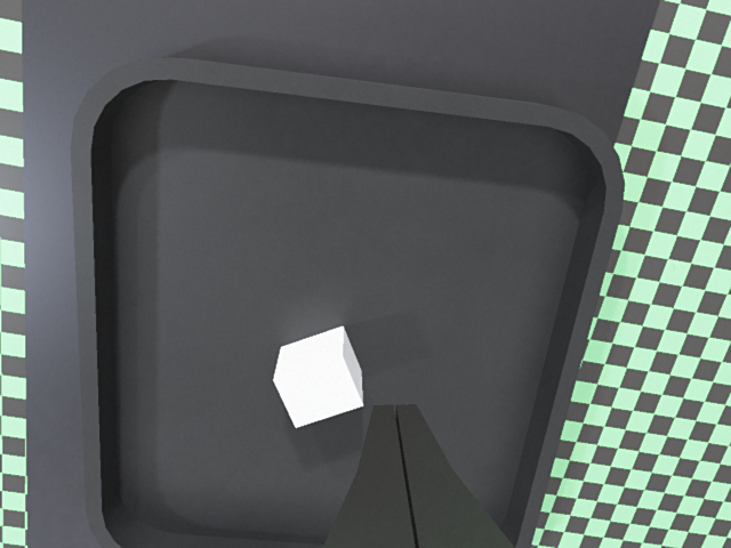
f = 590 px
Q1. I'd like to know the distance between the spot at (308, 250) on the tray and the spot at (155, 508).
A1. Looks like 16.4 centimeters.

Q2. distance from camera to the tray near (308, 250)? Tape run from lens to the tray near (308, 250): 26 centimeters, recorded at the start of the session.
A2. 26 centimeters.

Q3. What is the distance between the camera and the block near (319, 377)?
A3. Depth: 24.7 centimeters.

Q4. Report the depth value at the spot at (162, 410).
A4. 28.5 centimeters.

